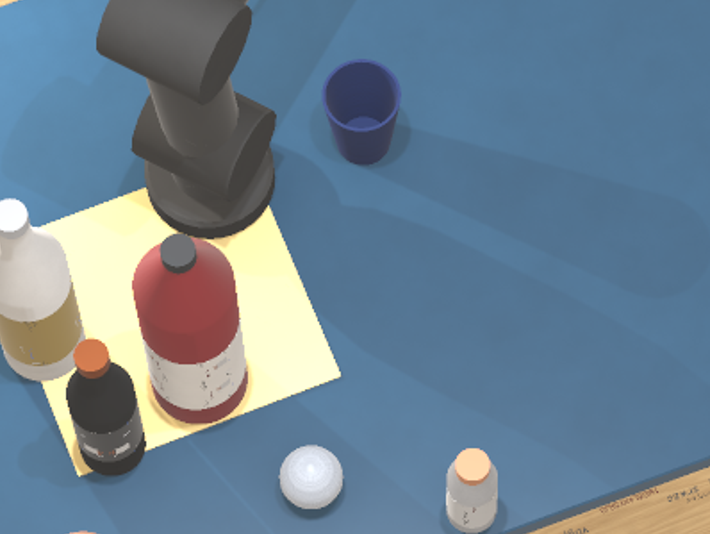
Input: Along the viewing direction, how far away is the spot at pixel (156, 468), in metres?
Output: 3.45 m
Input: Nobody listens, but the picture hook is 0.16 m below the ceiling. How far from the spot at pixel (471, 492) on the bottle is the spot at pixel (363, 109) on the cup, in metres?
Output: 0.42 m
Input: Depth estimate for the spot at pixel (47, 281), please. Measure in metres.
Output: 3.3 m
